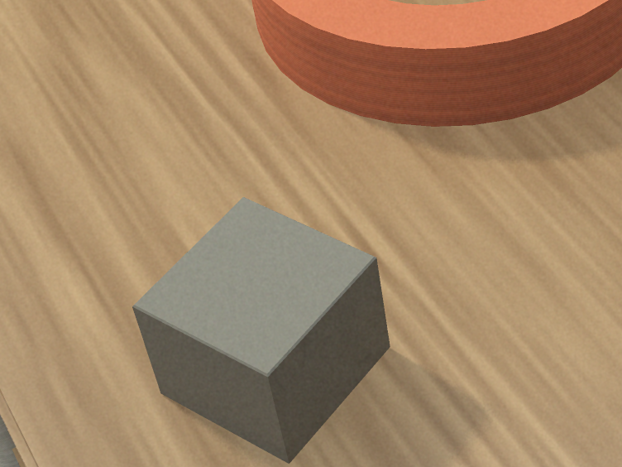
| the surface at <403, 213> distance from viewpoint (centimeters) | 35 |
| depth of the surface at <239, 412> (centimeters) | 31 |
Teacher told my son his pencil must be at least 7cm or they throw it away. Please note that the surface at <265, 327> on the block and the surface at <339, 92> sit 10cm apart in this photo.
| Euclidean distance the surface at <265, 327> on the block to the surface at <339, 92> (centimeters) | 10 |
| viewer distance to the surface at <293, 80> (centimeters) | 40 |
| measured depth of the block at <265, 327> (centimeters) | 31 |
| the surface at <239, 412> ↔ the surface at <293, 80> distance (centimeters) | 12 |
